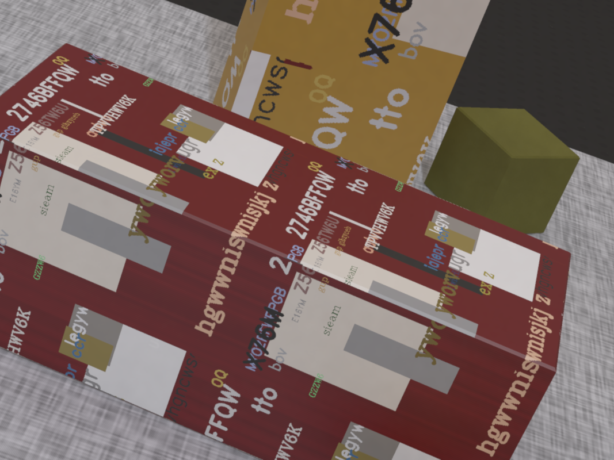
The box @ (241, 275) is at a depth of 40.1 cm.
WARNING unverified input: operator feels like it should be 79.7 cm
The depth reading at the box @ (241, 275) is 40.1 cm.
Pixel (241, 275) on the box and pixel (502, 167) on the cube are 22.1 cm apart.
